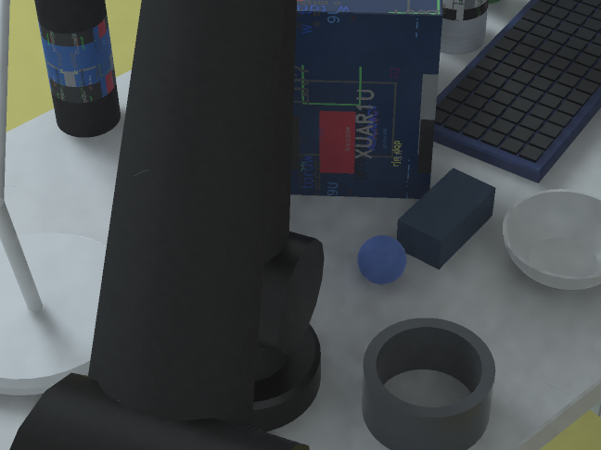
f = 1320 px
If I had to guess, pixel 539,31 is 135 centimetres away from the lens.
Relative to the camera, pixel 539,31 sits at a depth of 129.8 centimetres.
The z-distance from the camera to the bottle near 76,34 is 113.7 centimetres.
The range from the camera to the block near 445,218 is 108.1 centimetres.
